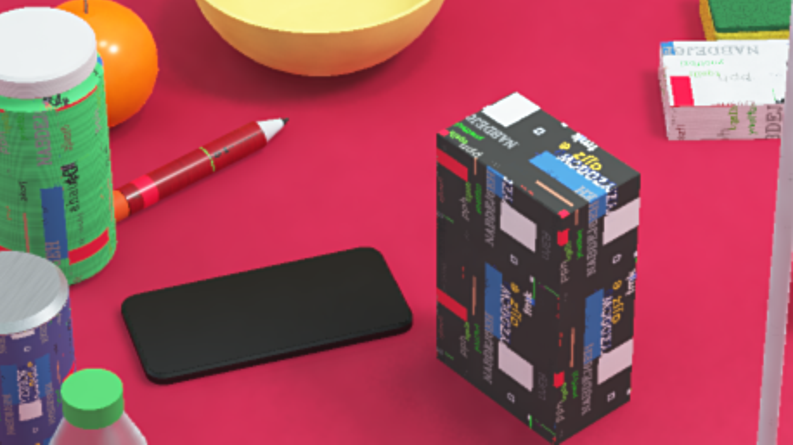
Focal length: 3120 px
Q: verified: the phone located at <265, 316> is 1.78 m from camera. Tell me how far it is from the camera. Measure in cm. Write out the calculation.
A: Depth = 178.0 cm (your figure)
So the depth is 178.0 cm.
